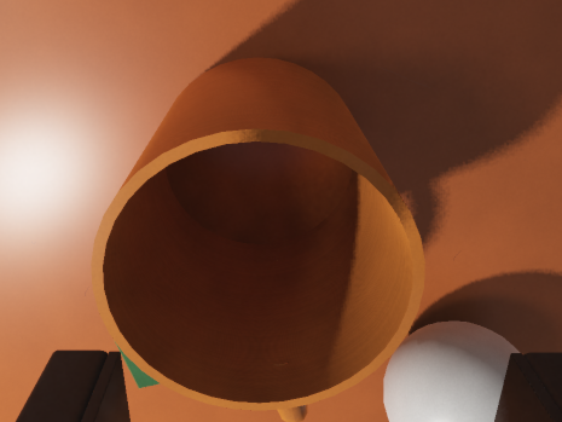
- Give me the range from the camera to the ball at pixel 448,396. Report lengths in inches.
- I'd say 8.2 inches.
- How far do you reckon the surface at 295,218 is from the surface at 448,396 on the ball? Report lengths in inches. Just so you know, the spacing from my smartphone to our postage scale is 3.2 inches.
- roughly 3.7 inches
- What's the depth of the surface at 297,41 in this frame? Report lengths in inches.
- Close to 7.7 inches.
